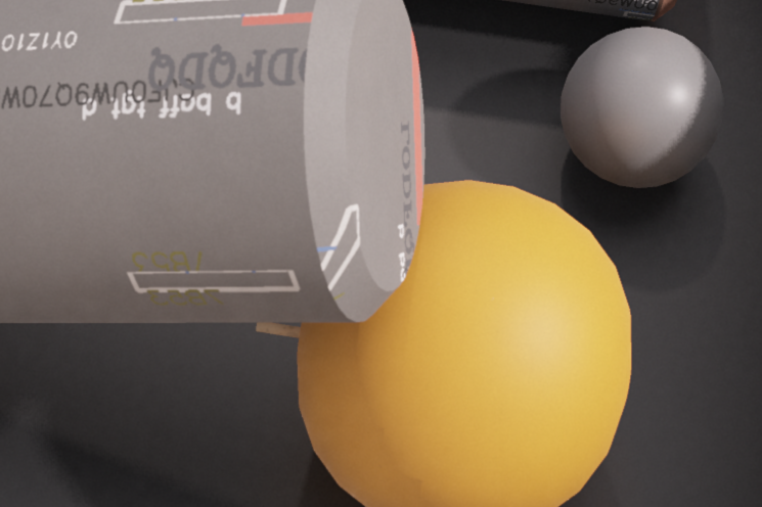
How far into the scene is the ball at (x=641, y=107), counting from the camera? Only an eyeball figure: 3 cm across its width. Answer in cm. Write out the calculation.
True size ≈ 3.9 cm
Edge pixels: (584, 165), (700, 49)
Apparent size = √((700 - 584)² + (165 - 49)²) = 164 px
Focal length ≈ 1960 px
Depth = focal length × true size / apparent size = 1960 × 3.9 / 164 = 46.6 cm
